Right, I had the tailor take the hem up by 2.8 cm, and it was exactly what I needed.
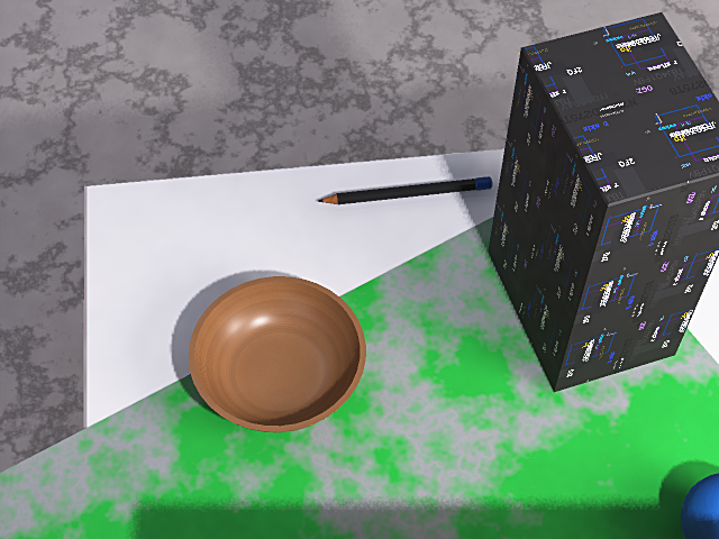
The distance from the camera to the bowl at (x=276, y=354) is 64.7 cm.
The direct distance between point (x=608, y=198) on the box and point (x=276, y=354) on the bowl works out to 21.1 cm.
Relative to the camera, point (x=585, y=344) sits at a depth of 60.4 cm.
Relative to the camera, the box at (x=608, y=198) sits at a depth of 50.7 cm.
